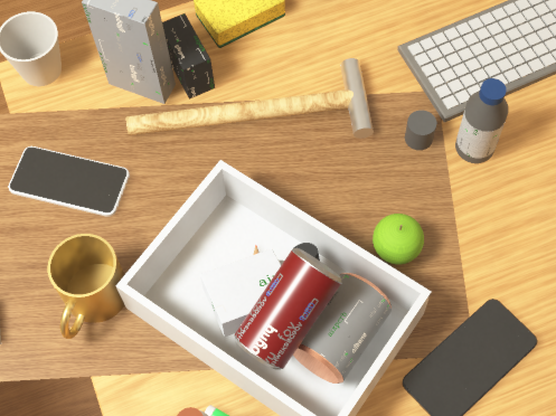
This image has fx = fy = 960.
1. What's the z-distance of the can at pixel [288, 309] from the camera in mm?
about 1029 mm
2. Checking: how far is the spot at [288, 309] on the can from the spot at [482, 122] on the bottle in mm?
about 344 mm
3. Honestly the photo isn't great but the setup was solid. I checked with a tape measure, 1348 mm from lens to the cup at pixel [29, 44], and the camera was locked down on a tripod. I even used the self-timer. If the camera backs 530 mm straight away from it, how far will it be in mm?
1878 mm
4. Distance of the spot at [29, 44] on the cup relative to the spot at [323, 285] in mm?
about 586 mm
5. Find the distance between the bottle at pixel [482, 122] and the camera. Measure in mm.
about 1187 mm
